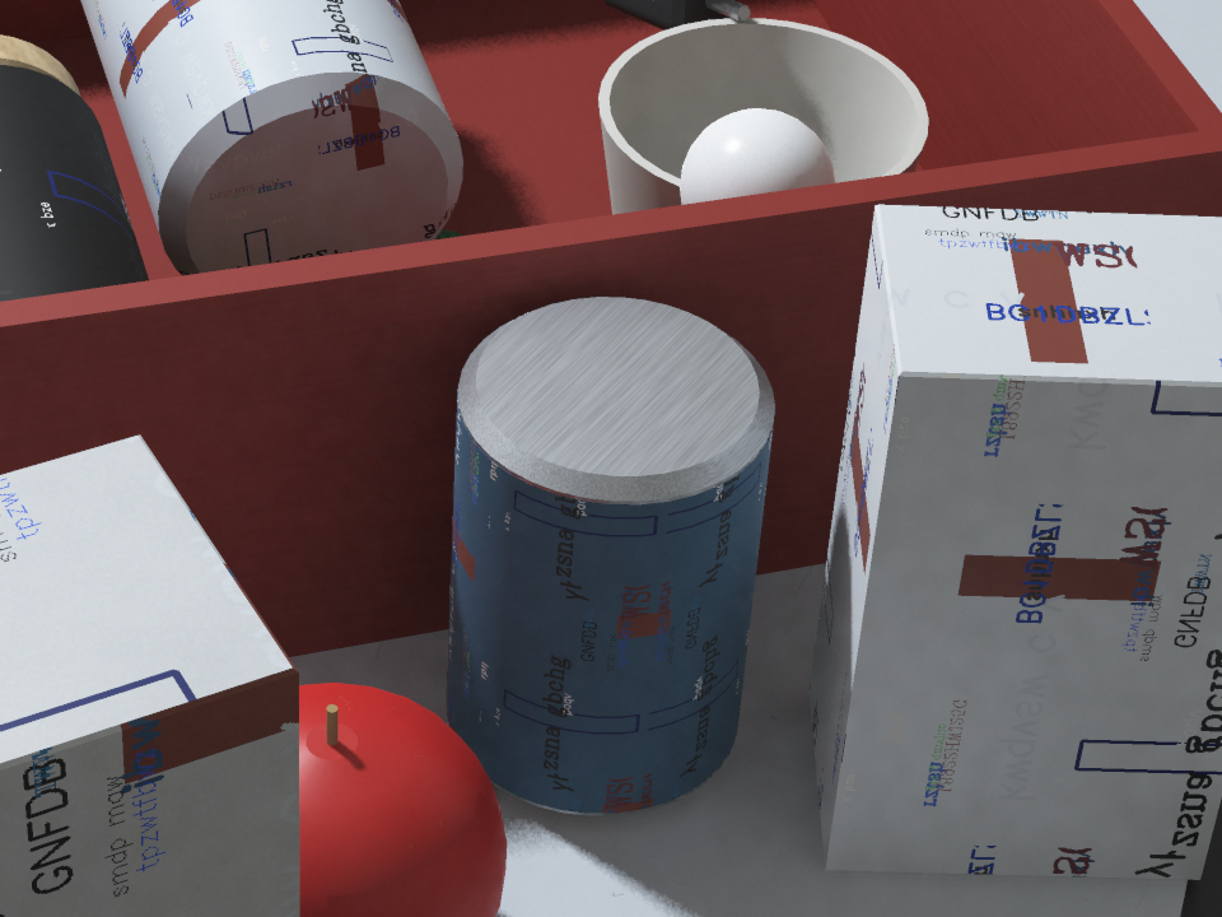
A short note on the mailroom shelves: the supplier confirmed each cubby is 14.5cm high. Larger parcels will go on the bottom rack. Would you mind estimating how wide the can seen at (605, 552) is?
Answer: About 7.2cm
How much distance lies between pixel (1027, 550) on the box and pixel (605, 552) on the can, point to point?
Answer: About 9.5cm
